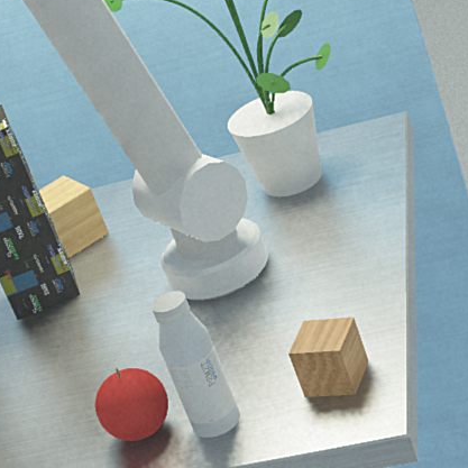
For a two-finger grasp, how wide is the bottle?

4 cm

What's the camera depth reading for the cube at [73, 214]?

172 cm

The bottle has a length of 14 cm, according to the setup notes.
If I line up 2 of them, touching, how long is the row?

28 cm

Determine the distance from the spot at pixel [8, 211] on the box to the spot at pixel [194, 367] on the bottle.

37 cm

